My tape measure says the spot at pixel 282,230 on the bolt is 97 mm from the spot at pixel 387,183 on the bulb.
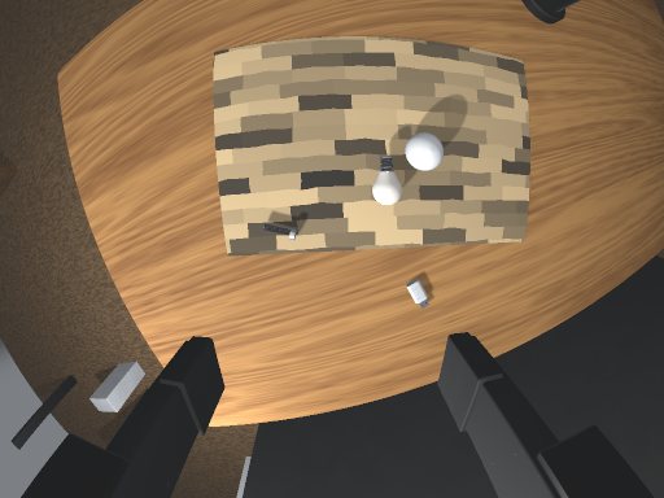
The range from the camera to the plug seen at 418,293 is 261 mm.
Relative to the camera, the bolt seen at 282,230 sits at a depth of 239 mm.
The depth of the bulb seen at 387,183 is 214 mm.
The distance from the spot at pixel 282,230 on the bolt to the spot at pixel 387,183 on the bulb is 97 mm.
